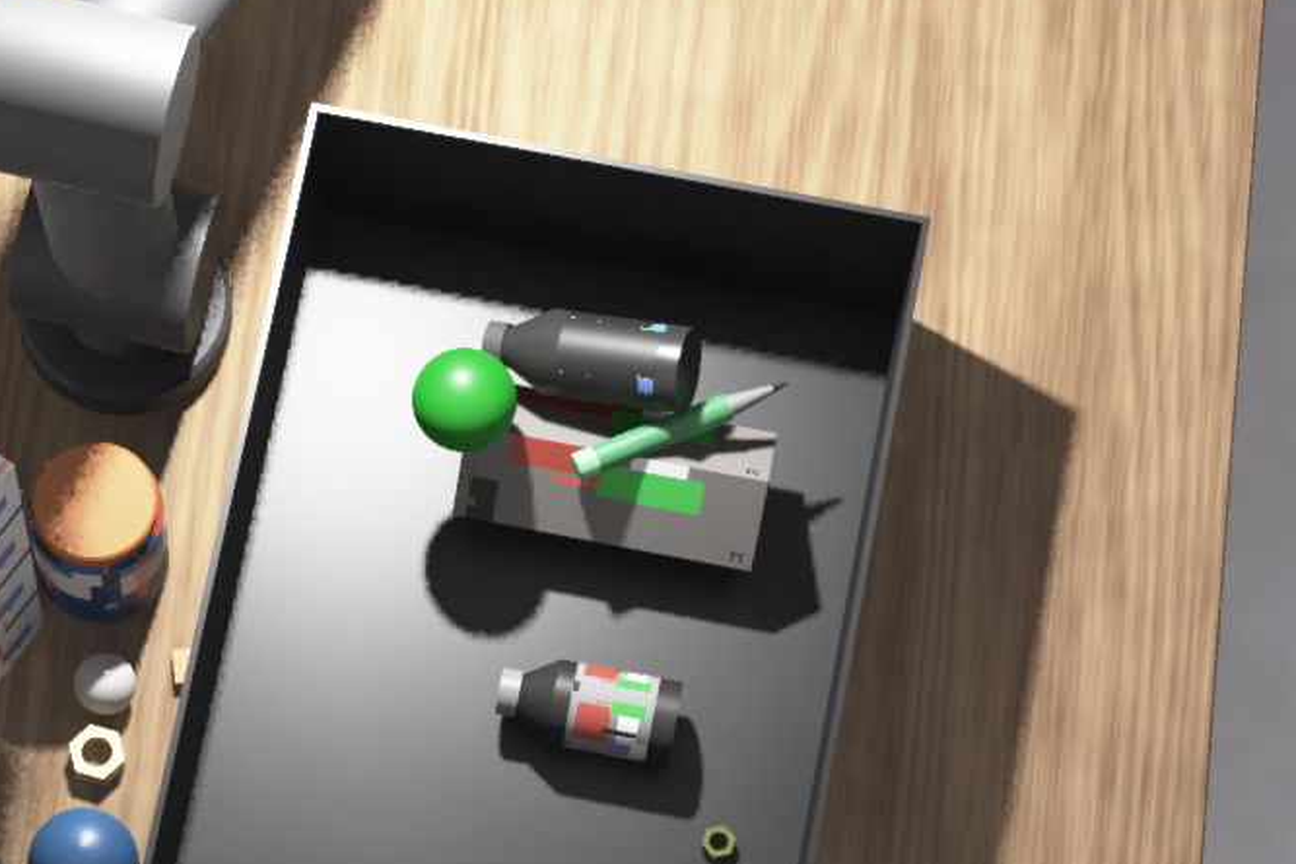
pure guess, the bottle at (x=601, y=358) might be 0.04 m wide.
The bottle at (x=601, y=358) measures 0.05 m across.
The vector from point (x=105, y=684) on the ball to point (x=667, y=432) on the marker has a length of 0.39 m.
